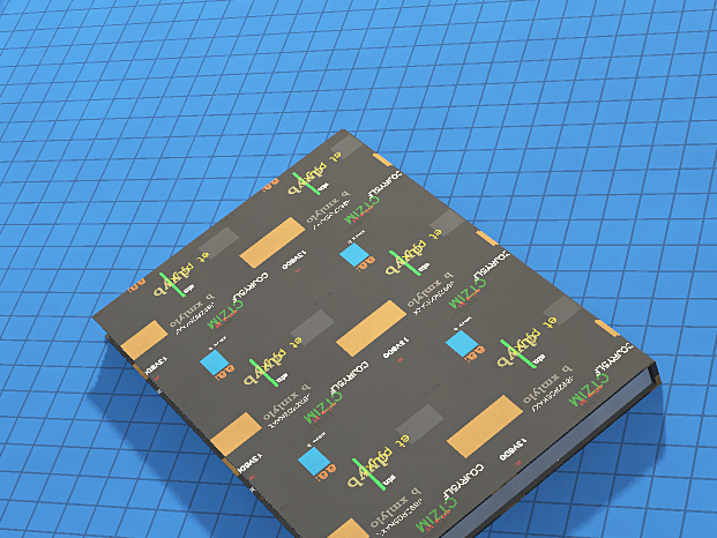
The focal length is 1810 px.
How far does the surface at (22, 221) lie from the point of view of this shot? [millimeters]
772
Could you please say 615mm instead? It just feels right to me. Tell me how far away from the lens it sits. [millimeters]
772
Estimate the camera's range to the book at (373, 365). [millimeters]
640
